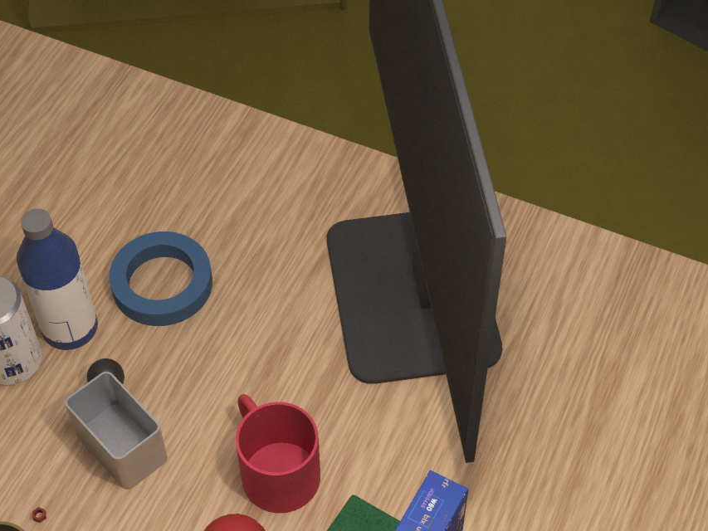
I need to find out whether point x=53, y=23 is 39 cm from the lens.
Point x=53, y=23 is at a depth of 284 cm.
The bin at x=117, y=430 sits 144 cm from the camera.
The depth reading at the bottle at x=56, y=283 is 140 cm.
